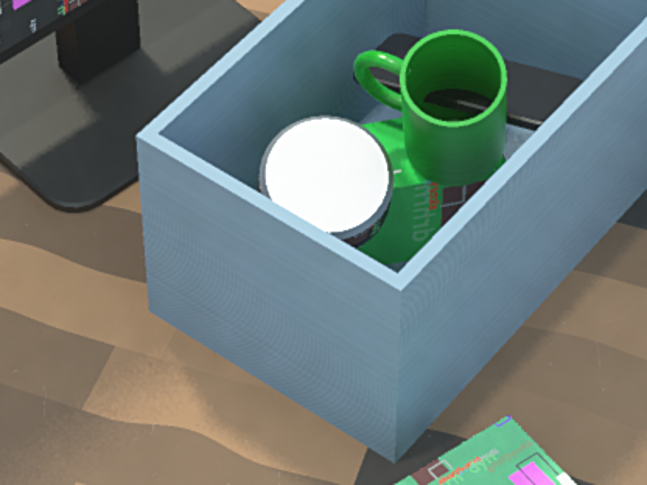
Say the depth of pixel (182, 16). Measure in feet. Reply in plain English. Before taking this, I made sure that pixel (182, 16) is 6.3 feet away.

From what you told me, 6.3 feet.

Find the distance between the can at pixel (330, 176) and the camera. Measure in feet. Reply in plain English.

The depth is 5.5 feet.

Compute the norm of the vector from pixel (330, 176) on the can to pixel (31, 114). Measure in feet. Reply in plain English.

I get 0.9 feet.

